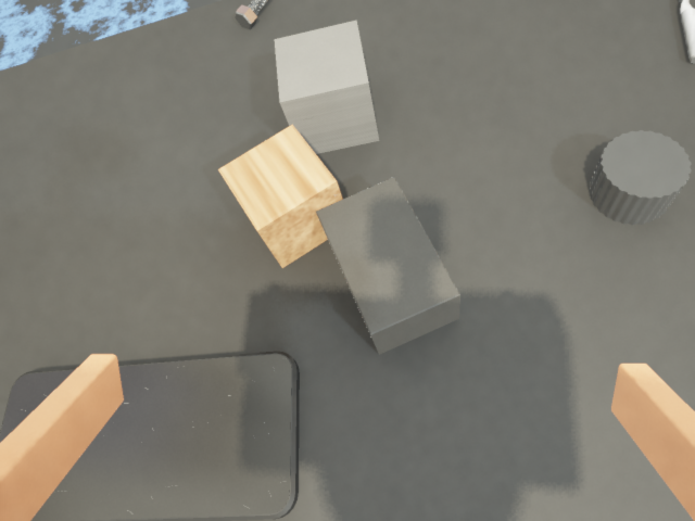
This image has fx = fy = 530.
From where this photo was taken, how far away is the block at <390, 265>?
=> Roughly 228 millimeters from the viewpoint.
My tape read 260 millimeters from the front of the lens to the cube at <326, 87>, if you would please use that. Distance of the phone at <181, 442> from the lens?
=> It's 233 millimeters away.
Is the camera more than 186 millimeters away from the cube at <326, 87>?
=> yes
